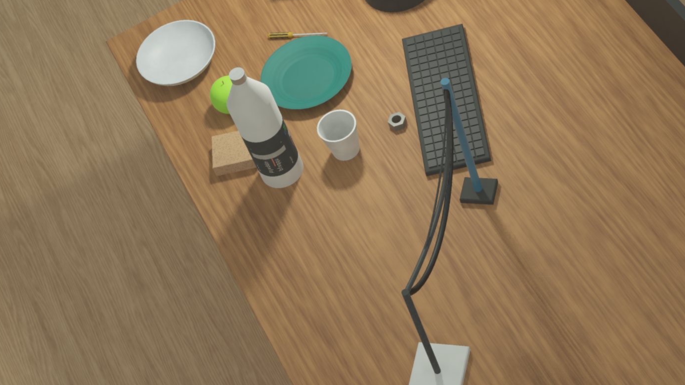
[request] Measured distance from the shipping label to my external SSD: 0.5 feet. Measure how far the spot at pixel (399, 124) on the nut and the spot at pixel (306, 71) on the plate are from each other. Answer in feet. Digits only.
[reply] 0.9
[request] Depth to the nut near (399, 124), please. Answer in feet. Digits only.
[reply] 10.4
